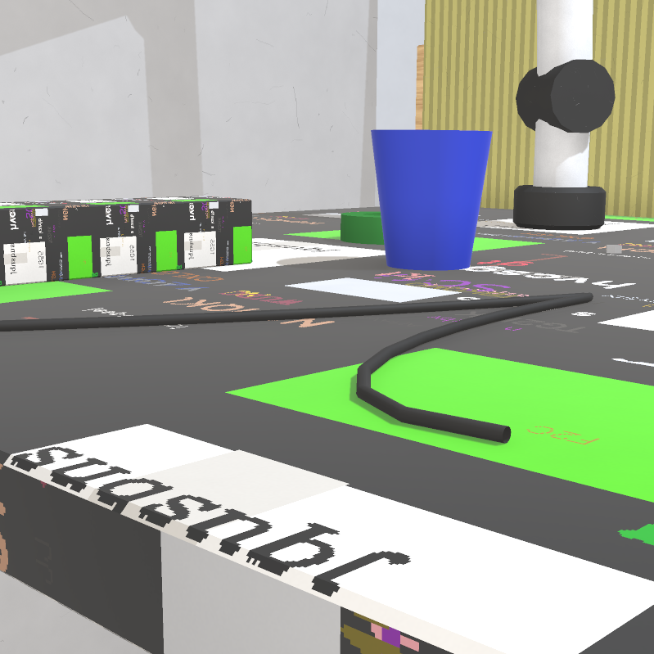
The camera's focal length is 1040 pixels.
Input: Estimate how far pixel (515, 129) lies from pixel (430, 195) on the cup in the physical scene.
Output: Approx. 612 millimetres.
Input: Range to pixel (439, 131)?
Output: Approx. 559 millimetres.
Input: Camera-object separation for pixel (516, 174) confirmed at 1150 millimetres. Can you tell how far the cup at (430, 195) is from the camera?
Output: Approx. 570 millimetres.
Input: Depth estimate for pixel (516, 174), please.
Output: 1150 millimetres.
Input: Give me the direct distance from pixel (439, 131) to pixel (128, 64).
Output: Approx. 556 millimetres.
